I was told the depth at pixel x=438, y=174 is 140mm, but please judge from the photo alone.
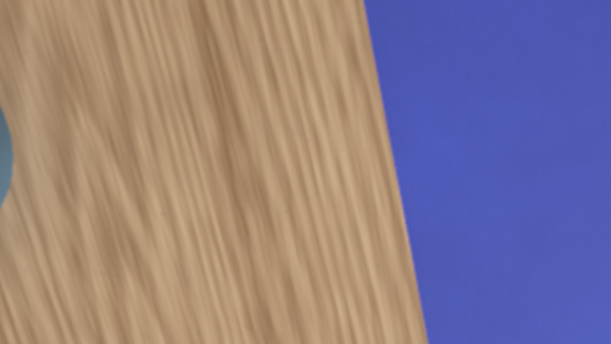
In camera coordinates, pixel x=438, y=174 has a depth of 293mm.
